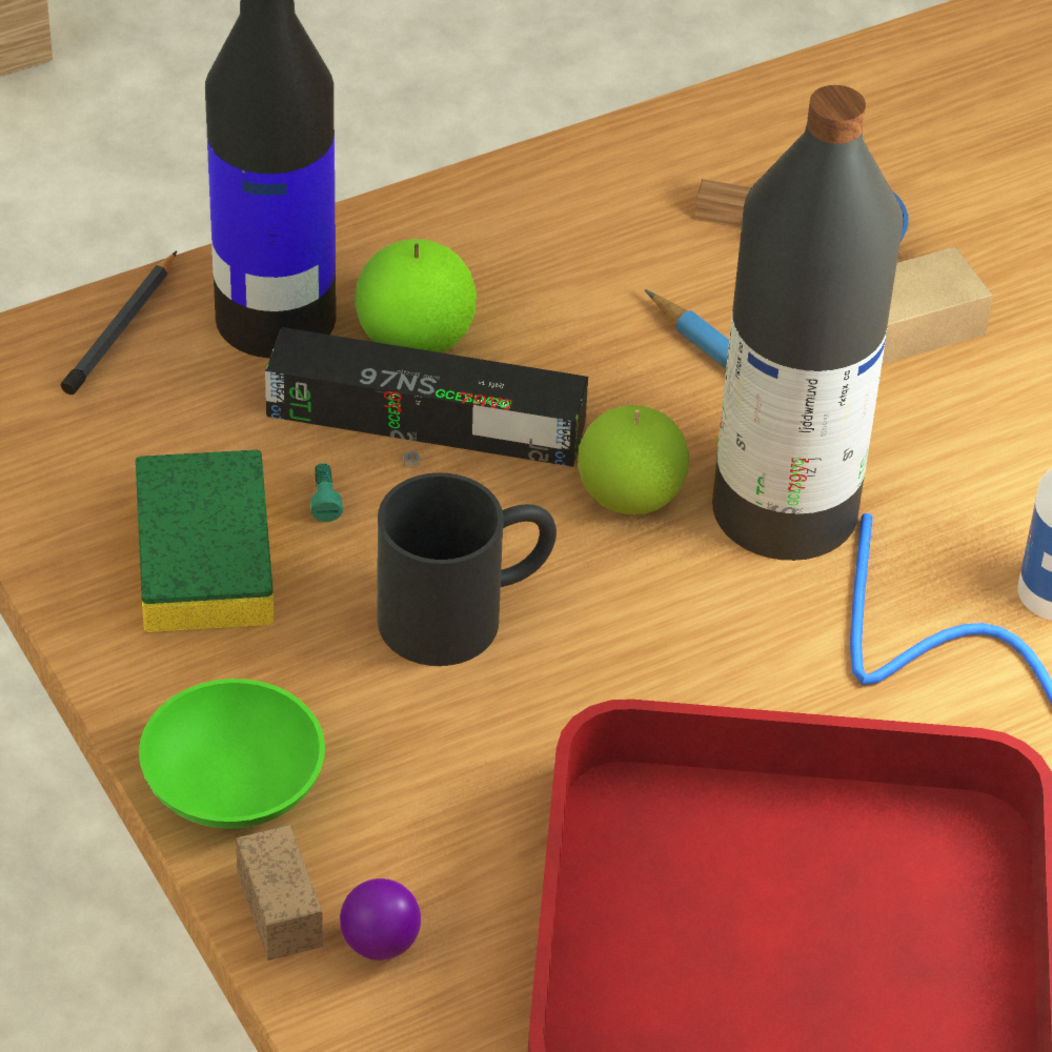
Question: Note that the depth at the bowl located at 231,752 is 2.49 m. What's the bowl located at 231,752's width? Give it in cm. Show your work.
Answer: Distance ≈ 249.0 cm (given)
Endpoints: (139, 753), (324, 753)
Apparent size = 324 − 139 = 185 px
Focal length ≈ 3350 px
Real size = distance × apparent size / focal length = 249.0 × 185 / 3350 = 13.8 cm
